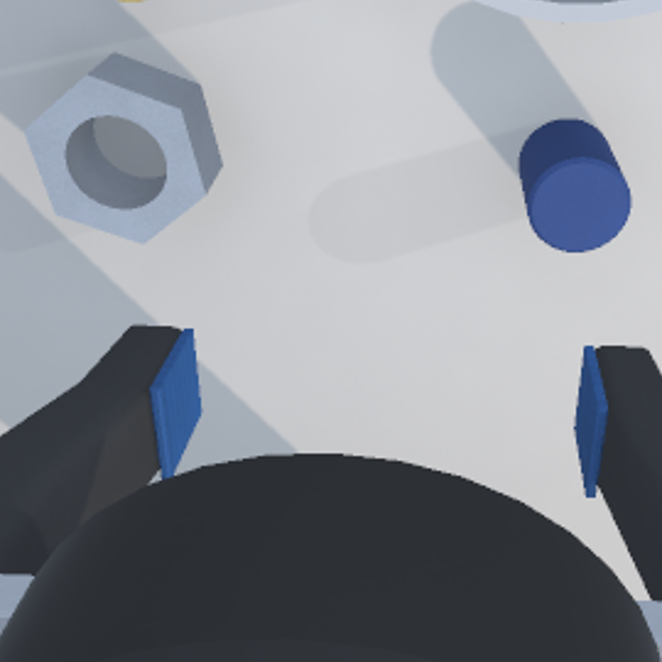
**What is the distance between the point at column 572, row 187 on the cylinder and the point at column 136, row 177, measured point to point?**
11.7 centimeters

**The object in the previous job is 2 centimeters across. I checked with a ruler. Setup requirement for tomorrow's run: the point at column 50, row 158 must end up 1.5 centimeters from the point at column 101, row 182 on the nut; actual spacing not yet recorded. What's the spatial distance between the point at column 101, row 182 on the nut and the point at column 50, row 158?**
1.6 centimeters

